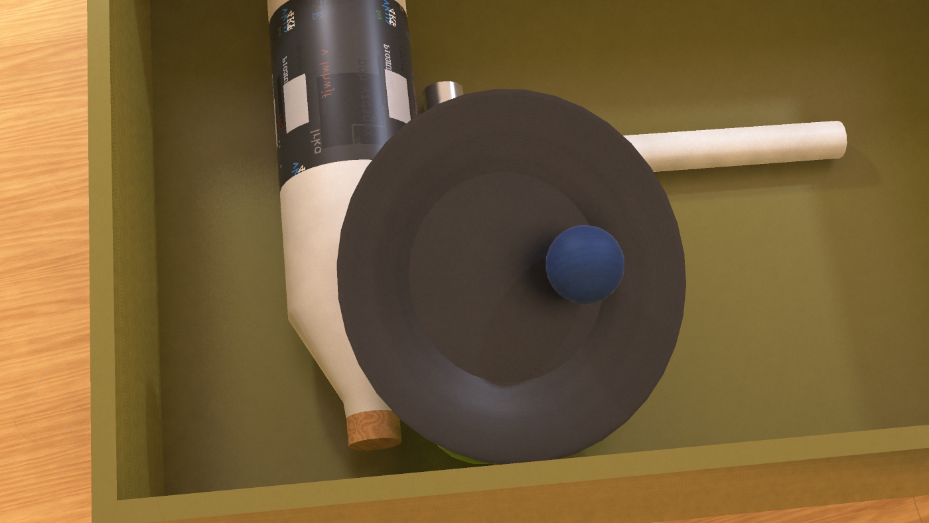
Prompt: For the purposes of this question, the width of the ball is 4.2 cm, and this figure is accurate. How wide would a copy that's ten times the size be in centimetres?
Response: 42 cm

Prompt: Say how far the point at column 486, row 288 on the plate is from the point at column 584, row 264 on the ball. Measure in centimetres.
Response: 5.9 cm

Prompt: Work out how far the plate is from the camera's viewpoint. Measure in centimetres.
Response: 69 cm

